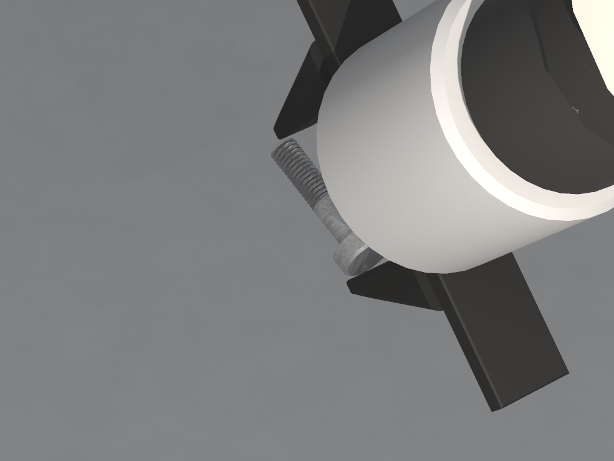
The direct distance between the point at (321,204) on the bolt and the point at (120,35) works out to 258.5 cm.
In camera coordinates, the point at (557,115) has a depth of 58.5 cm.
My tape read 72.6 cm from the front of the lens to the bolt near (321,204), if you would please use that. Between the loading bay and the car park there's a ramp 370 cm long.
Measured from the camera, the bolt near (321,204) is 72.6 cm away.
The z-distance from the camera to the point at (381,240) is 66 cm.
